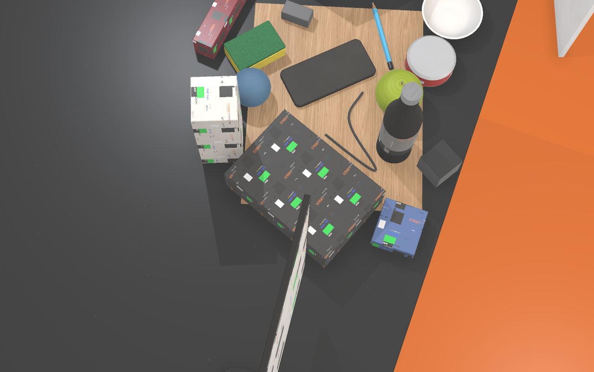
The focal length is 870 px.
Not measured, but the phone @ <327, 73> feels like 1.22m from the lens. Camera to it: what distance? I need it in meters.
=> 1.51
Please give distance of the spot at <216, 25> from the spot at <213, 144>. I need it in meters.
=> 0.24
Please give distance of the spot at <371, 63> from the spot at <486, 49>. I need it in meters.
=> 0.21
